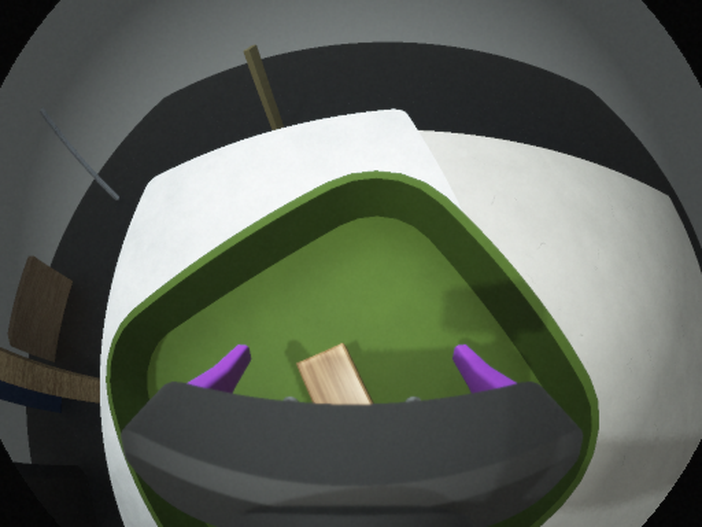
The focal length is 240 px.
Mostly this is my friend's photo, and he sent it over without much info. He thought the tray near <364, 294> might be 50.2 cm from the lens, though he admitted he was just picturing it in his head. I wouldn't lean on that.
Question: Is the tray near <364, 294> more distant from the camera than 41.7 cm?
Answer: no

